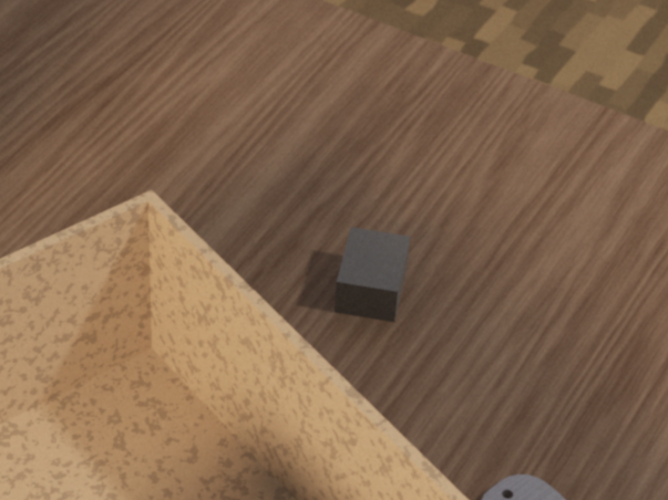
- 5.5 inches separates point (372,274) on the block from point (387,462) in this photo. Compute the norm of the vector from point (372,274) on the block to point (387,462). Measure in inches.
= 5.5
